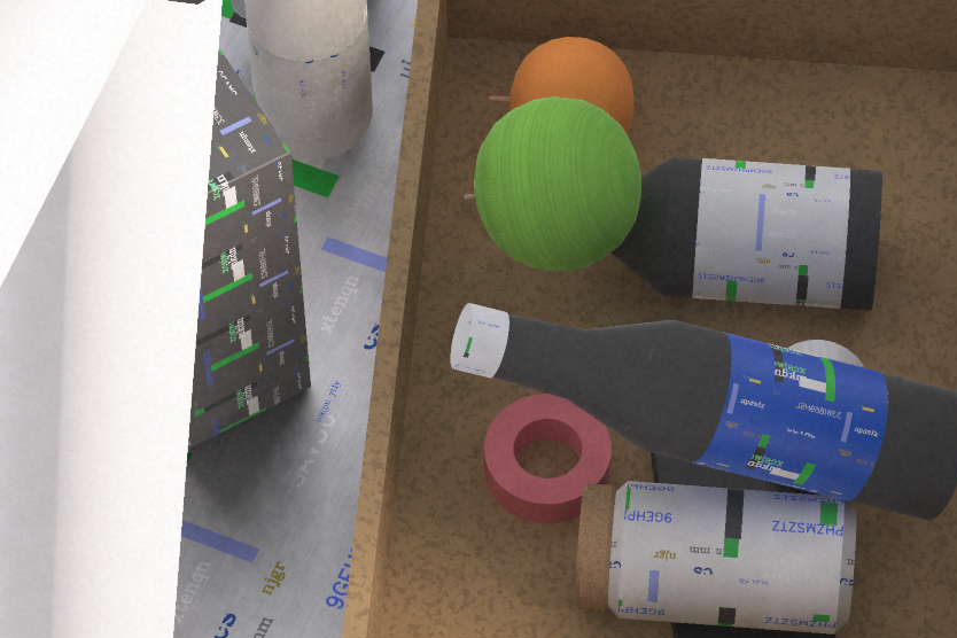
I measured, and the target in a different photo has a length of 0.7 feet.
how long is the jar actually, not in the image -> 0.4 feet
